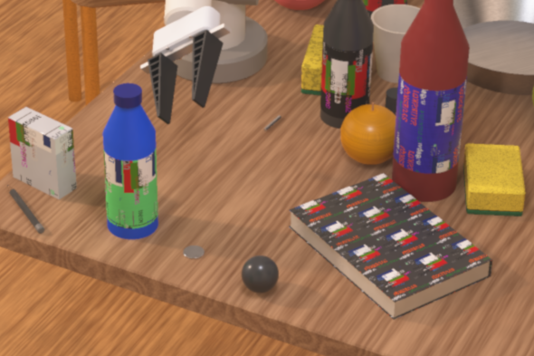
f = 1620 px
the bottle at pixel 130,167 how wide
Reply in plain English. Just about 0.05 m.
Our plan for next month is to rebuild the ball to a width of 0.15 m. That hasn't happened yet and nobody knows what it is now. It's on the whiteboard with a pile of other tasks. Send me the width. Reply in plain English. Around 0.04 m, I'd say.
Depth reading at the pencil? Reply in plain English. 1.81 m from the camera.
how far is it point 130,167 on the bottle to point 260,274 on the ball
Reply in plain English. It's about 0.18 m.
